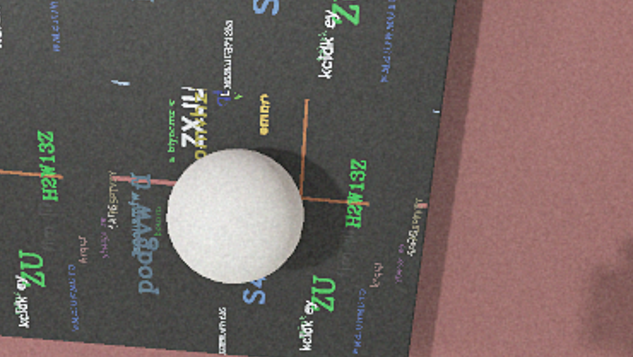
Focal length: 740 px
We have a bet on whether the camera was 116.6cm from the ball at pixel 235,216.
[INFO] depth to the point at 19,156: 26.1cm.
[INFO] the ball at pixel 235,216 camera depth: 21.8cm.
